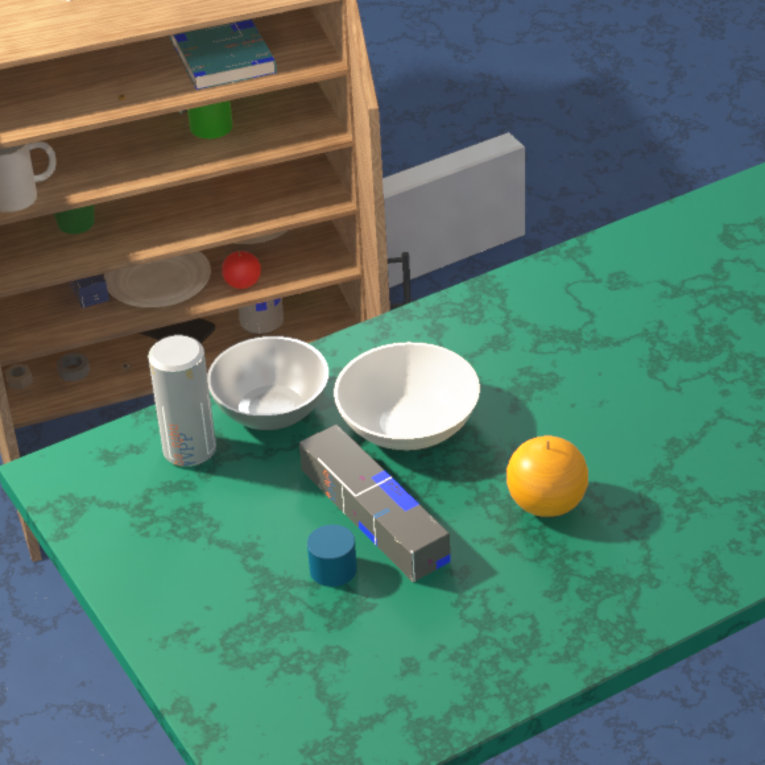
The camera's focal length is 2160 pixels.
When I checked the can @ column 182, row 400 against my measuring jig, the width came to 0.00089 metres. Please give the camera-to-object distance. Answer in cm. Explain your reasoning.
0.00089 metres can't be right, so I'll go by the picture.
Physical span ≈ 5.1 cm
Edge pixels: (156, 405), (209, 397)
Span in pixels = √((209 − 156)² + (405 − 397)²) = 54 px
Distance from the camera = focal length × physical span ÷ span in pixels = 2160 × 5.1 ÷ 54 = 204.0 cm
